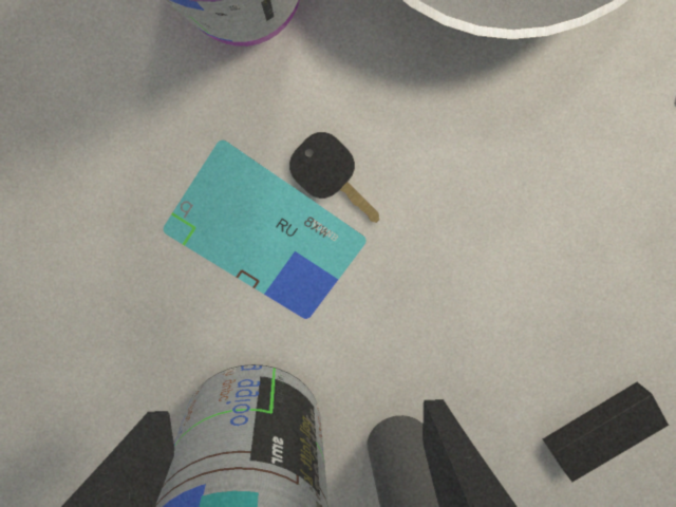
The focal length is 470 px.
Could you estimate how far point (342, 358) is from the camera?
0.257 metres

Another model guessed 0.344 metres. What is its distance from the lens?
0.257 metres

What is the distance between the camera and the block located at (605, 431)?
0.271 metres

